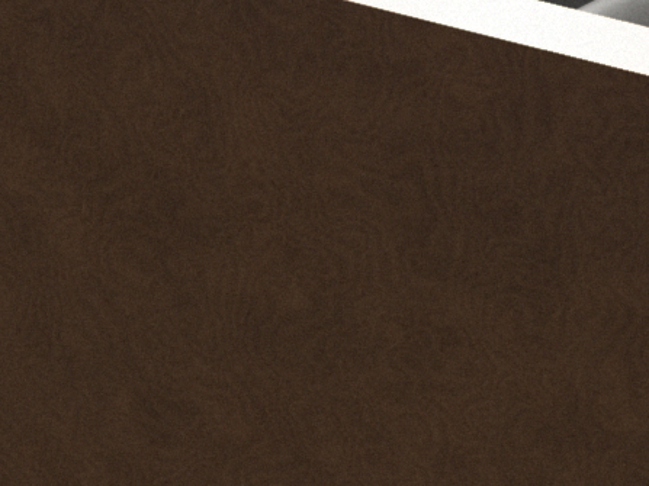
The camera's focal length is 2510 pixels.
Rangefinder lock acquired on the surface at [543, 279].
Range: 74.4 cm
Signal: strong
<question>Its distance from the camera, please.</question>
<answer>74.4 cm.</answer>
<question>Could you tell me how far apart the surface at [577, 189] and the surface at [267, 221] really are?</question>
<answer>10.8 cm.</answer>
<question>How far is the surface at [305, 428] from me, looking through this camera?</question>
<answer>83.2 cm.</answer>
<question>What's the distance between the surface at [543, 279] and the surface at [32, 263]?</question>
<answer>18.7 cm.</answer>
